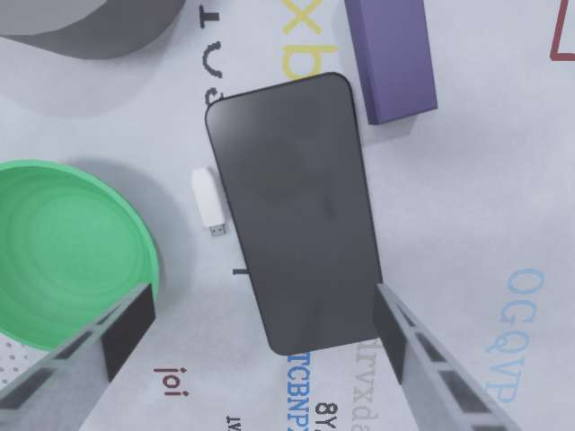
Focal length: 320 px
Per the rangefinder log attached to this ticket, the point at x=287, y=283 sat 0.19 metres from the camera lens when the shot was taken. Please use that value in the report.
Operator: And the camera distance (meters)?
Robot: 0.19 metres
